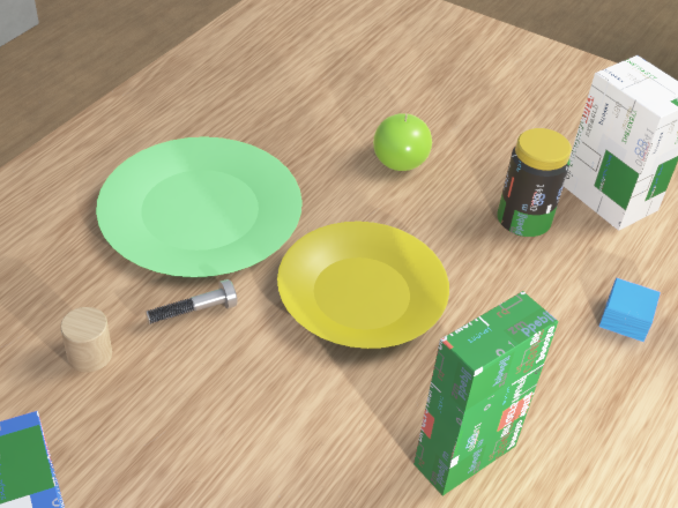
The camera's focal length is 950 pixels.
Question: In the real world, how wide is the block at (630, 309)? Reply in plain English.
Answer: Maybe 47 millimeters.

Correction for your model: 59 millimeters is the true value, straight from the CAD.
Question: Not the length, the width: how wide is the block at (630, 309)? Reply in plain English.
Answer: The stated value is 59 millimeters.

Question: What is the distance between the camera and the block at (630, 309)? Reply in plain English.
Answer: Depth: 1231 millimeters.

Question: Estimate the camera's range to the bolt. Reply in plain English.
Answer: That's 1254 millimeters.

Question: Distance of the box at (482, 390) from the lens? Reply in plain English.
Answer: 960 millimeters.

